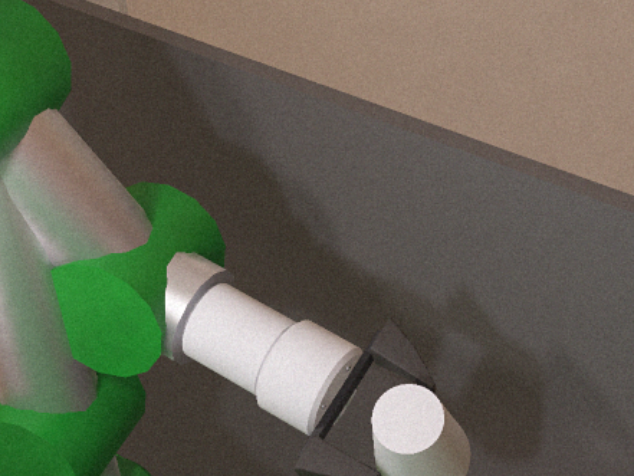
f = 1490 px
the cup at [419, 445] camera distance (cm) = 105
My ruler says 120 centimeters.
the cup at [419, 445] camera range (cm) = 120
